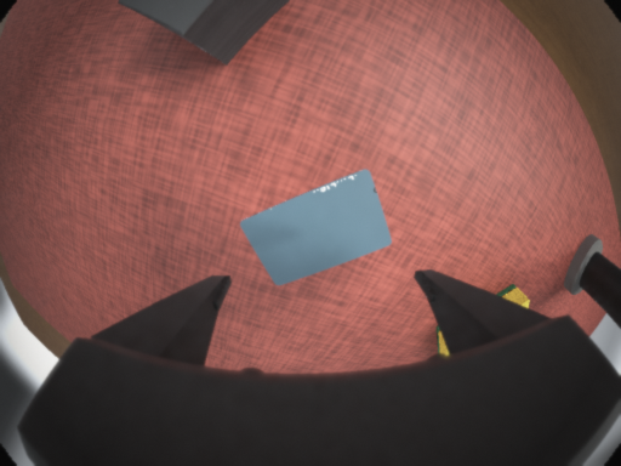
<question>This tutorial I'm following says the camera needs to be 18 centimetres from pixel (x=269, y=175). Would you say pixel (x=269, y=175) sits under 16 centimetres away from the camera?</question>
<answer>Yes</answer>
